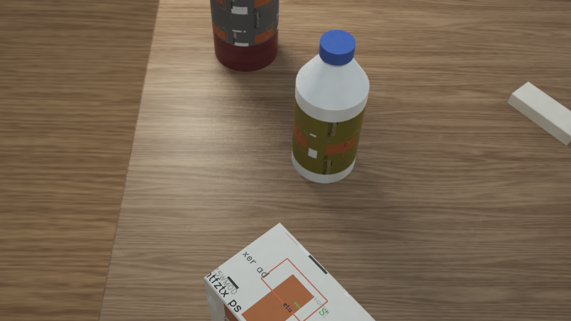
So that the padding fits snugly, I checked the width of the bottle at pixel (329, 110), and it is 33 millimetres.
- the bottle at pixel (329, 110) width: 33 millimetres
